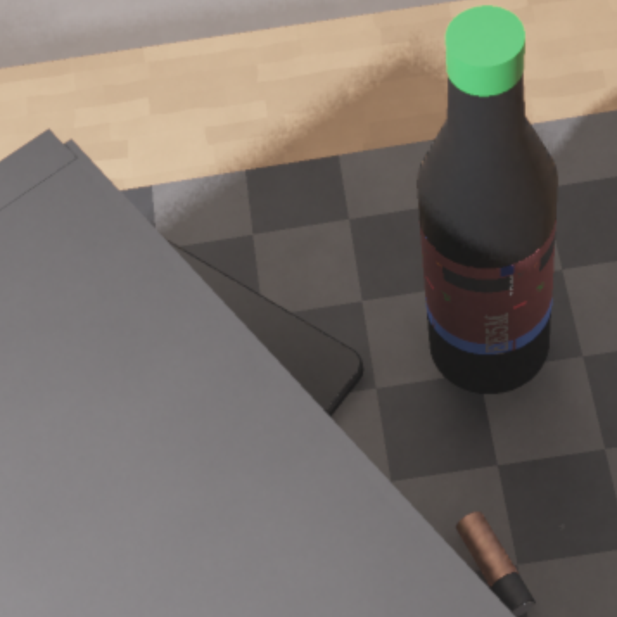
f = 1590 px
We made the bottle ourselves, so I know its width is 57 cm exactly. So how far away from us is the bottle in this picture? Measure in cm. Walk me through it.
57 cm can't be right, so I'll go by the picture.
Actual span ≈ 5.7 cm
Endpoints: (419, 199), (555, 199)
Span in the image = 555 - 419 = 136 px
Depth = focal length × actual span / span in the image = 1590 × 5.7 / 136 = 66.6 cm
